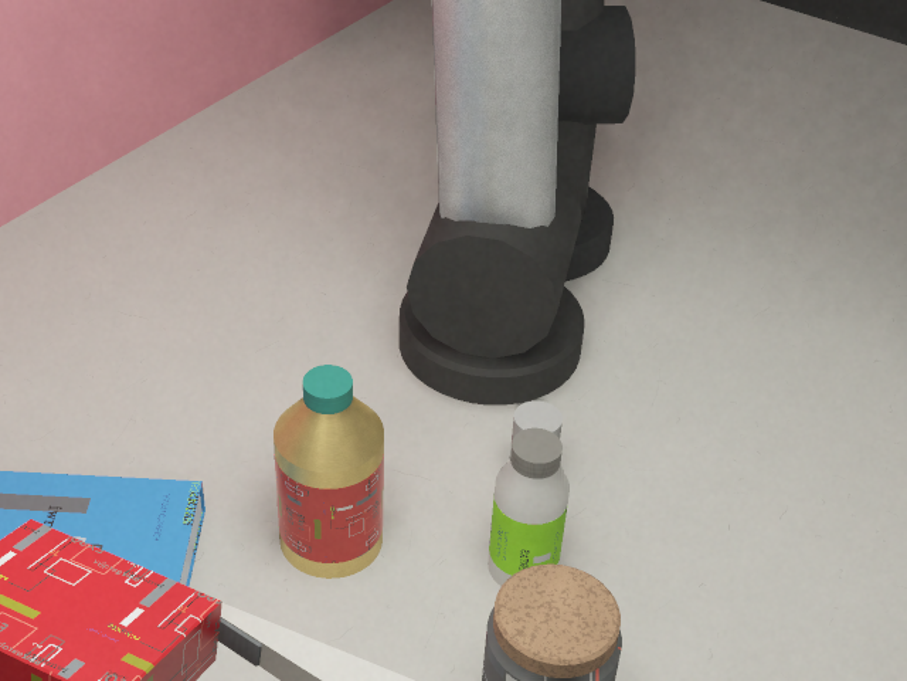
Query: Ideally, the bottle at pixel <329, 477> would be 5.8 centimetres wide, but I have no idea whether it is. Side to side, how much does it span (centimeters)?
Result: 6.6 centimetres
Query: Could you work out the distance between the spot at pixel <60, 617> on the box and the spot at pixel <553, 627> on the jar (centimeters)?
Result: 30.8 centimetres
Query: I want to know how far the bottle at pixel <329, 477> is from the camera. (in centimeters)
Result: 79.6 centimetres
